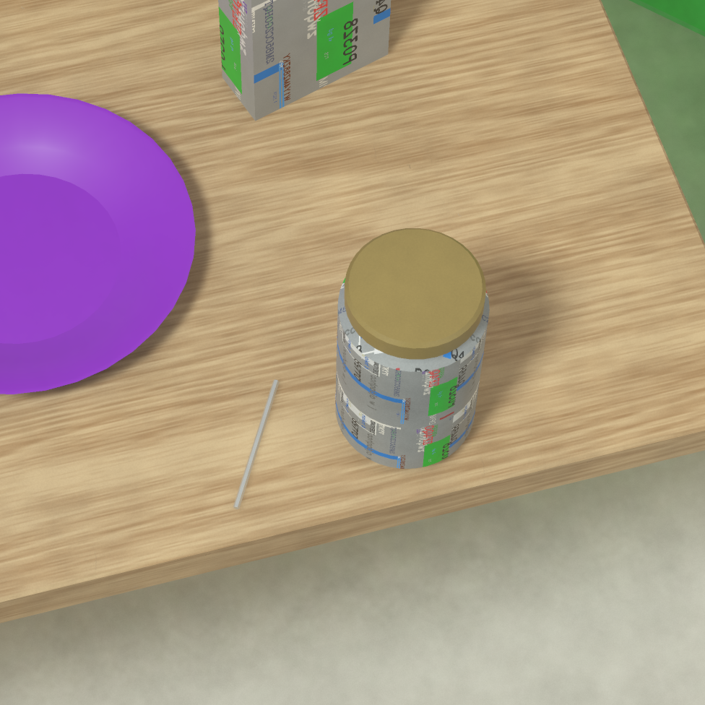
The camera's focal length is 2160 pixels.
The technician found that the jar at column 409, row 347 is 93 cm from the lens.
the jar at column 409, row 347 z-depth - 93 cm
